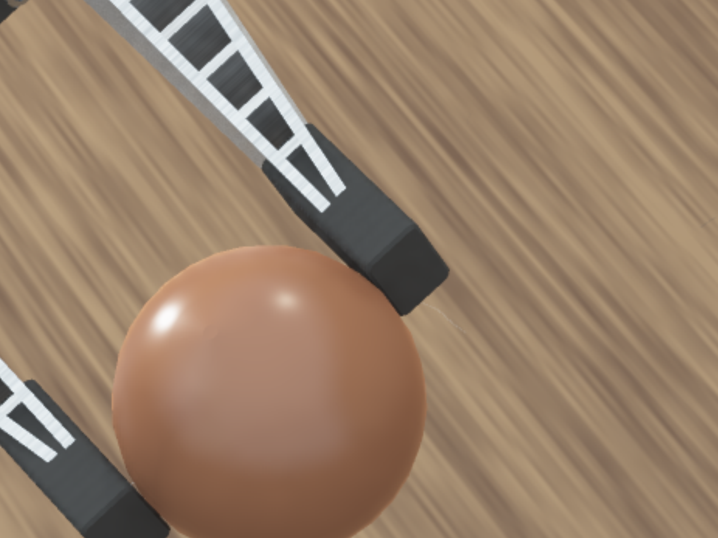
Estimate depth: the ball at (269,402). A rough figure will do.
64 centimetres
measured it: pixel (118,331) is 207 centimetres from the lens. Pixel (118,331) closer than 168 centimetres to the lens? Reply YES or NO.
NO
